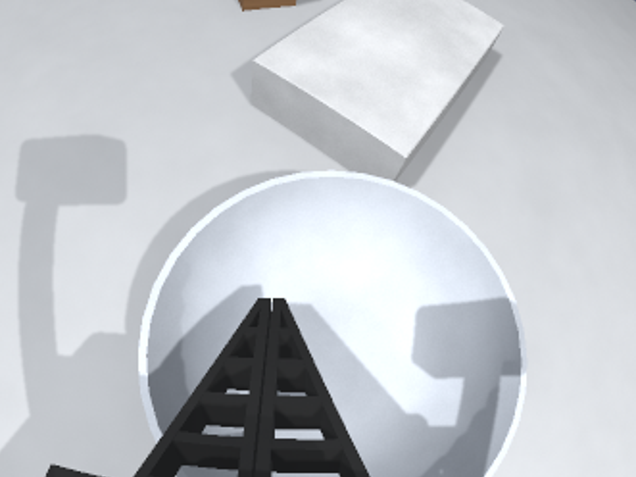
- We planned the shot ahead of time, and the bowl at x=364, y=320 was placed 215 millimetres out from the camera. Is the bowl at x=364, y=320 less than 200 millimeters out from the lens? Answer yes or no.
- no
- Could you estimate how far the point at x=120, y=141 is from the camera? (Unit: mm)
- 242 millimeters
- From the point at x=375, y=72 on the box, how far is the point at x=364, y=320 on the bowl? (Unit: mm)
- 152 millimeters
